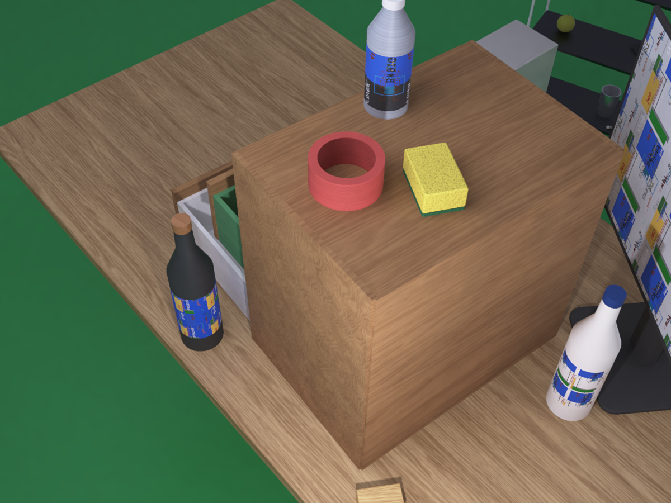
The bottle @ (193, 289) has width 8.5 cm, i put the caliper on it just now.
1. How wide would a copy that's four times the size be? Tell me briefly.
Going by the figure you gave, it's 34 cm.
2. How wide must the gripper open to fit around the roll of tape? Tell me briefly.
11.1 cm wide.
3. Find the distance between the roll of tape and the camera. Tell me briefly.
The camera is 130.9 cm from the roll of tape.
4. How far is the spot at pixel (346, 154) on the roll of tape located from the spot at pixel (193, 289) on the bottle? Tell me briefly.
It comes to 43.2 cm.
